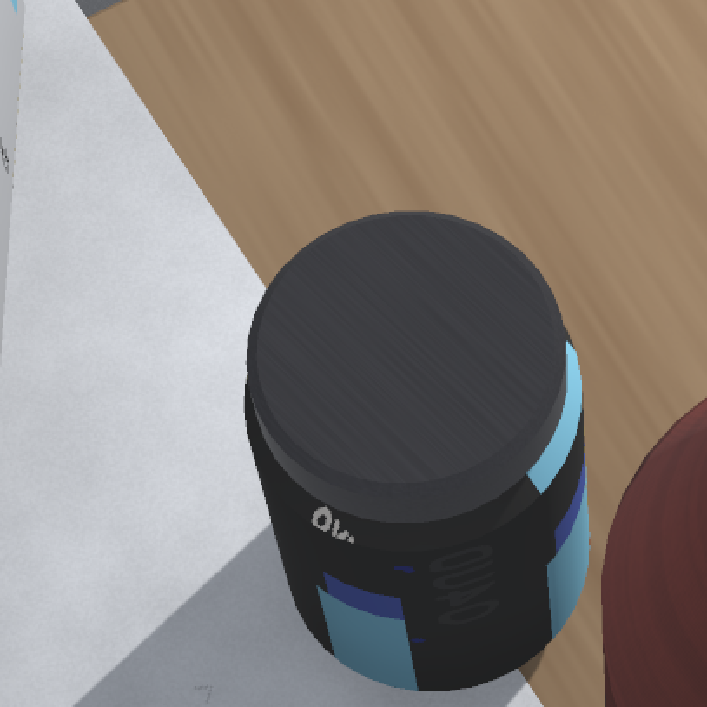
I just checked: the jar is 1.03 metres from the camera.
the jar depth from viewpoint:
1.03 metres.
